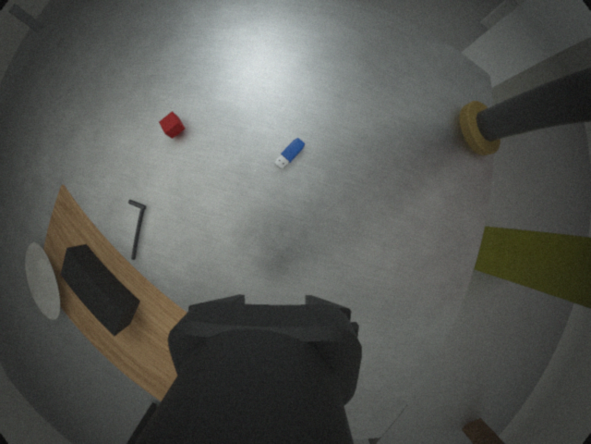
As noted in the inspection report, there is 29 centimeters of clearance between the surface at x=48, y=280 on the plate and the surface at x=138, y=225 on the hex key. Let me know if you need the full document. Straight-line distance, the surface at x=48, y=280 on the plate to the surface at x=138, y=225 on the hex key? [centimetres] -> 29 cm
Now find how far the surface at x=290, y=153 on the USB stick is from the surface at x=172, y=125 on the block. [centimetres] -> about 14.3 cm
